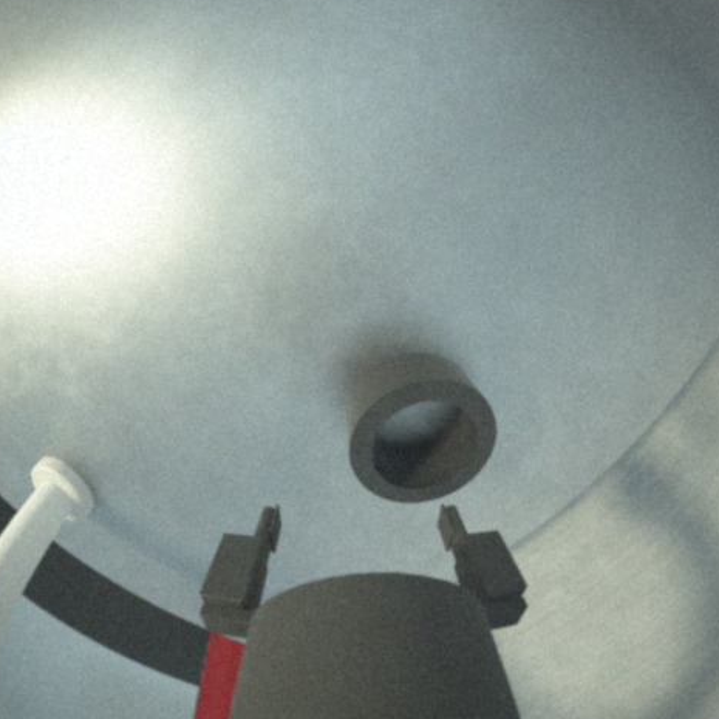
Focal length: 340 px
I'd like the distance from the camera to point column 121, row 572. The depth is 34.7 cm.
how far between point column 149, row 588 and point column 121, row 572 Close to 5 cm.
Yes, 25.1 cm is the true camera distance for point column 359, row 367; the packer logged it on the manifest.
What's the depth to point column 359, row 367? The depth is 25.1 cm.
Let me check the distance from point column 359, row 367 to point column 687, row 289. 36.8 cm
